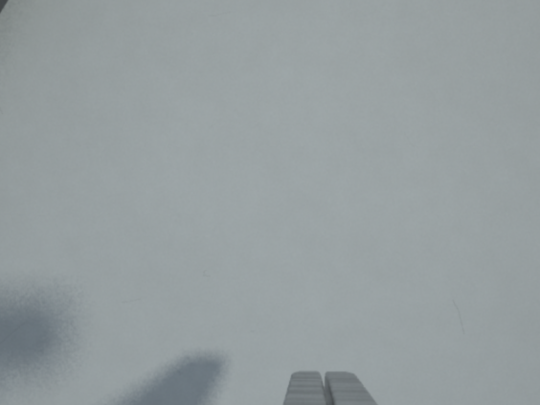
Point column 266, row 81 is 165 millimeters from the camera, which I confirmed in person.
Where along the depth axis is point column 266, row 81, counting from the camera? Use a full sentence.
Point column 266, row 81 sits 165 millimeters from the camera.
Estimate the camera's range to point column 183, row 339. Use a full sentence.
Measured from the camera, point column 183, row 339 is 187 millimeters away.
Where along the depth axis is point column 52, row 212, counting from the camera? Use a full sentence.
Relative to the camera, point column 52, row 212 sits at a depth of 172 millimeters.
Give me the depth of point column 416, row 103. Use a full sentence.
The depth at point column 416, row 103 is 169 millimeters.
